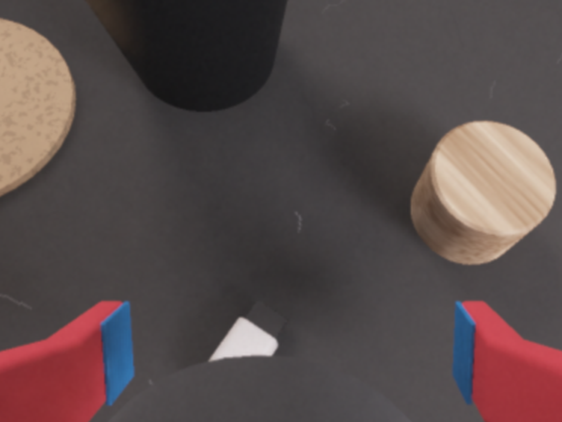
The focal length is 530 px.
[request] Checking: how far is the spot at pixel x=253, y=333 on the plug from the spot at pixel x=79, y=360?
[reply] approximately 2.4in
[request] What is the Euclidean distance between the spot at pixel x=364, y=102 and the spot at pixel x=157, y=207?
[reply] approximately 3.9in
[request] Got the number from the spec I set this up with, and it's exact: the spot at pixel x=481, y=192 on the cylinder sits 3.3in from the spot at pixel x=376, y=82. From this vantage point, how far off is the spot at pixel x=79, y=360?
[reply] approximately 5.4in
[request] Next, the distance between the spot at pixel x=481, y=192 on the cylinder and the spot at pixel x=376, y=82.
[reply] 3.3in
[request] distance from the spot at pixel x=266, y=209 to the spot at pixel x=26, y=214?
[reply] approximately 3.6in
